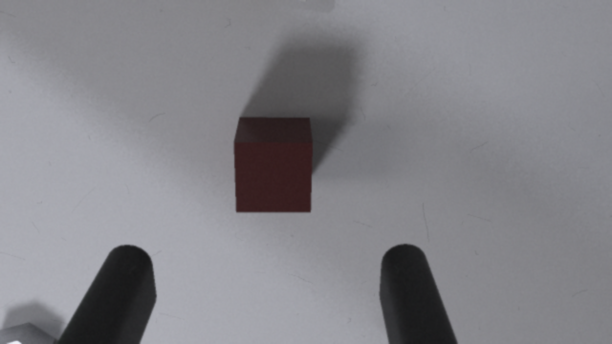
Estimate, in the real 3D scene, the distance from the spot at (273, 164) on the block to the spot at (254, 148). 0.9 centimeters
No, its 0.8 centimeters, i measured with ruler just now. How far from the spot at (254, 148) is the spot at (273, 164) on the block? 0.8 centimeters
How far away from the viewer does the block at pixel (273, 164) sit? 18.3 centimeters
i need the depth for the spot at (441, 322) 10.9 centimeters
